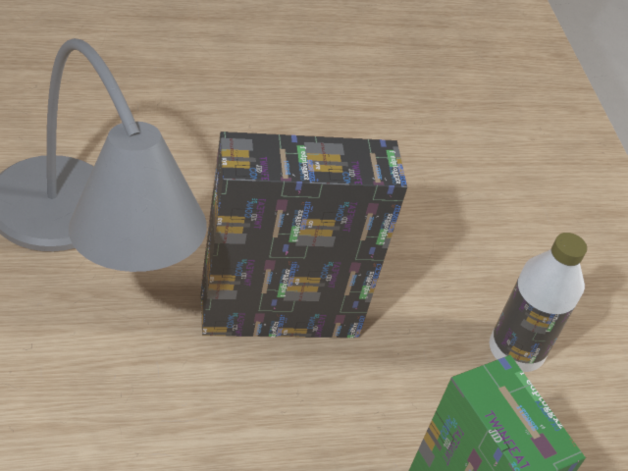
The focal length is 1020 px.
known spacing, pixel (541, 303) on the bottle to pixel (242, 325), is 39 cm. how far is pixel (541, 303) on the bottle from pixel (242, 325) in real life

39 cm.

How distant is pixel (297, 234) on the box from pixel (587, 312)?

51.8 cm.

